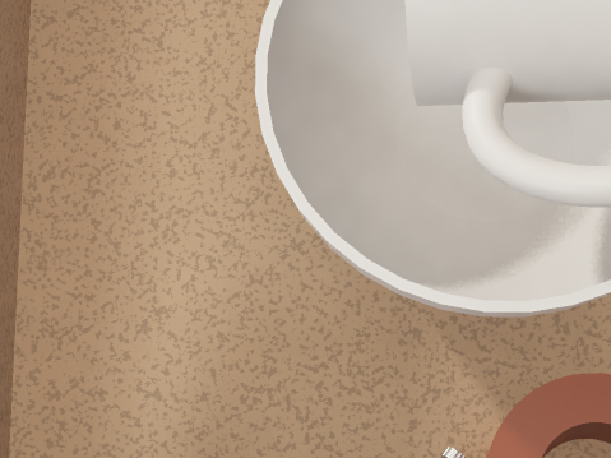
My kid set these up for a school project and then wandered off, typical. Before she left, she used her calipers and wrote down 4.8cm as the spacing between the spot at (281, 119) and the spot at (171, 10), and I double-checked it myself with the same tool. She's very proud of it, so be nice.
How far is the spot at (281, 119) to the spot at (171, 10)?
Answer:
4.8cm.
